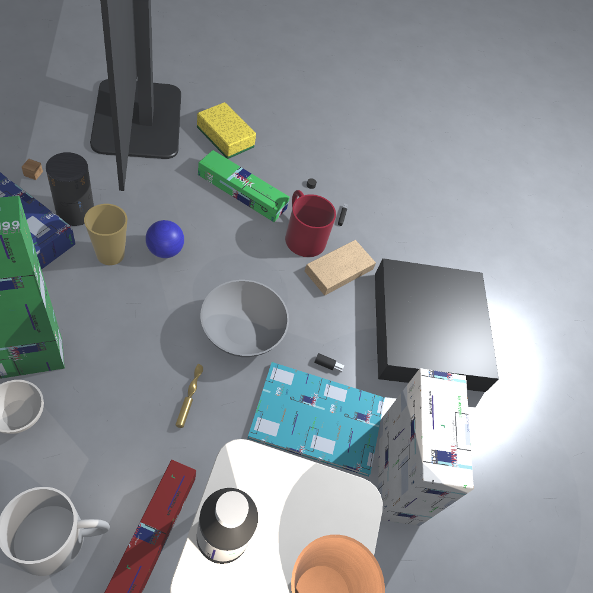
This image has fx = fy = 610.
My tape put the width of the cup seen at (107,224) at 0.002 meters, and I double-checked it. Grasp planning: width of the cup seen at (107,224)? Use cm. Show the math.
0.002 meters can't be right, so I'll go by the picture.
Depth ≈ 98.9 cm
Edges: (90, 239), (126, 227)
Span in pixels = √((126 - 90)² + (239 - 227)²) = 38 px
Real span = depth · span in pixels / focal length = 98.9 · 38 / 610 = 6.2 cm
